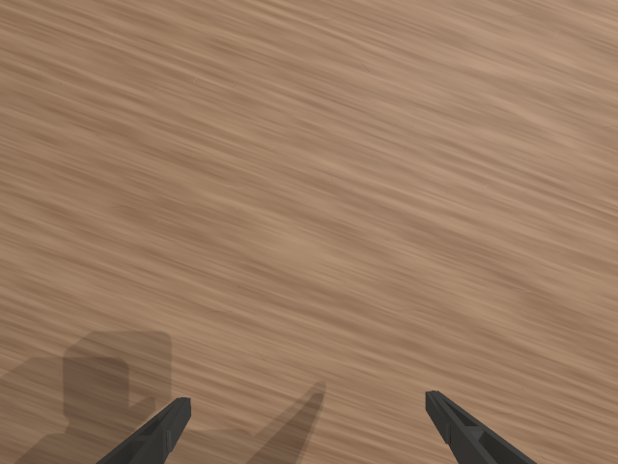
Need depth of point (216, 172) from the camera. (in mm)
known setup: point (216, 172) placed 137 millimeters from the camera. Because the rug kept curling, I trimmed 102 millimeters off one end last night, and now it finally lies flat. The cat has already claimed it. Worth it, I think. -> 137 millimeters
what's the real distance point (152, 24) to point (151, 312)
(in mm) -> 122 millimeters
